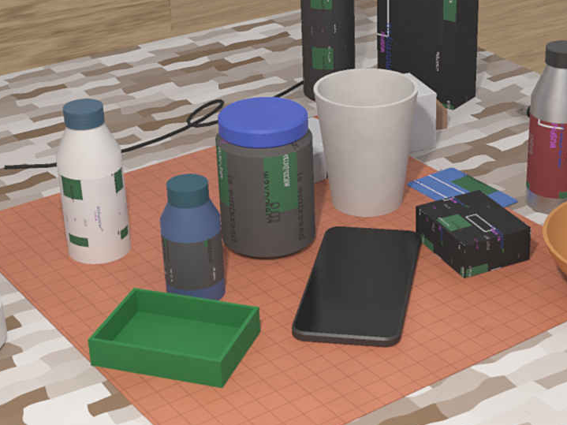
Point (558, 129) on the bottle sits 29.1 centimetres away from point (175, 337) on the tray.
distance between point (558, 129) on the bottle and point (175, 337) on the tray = 29.1 centimetres
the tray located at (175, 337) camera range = 74.1 centimetres
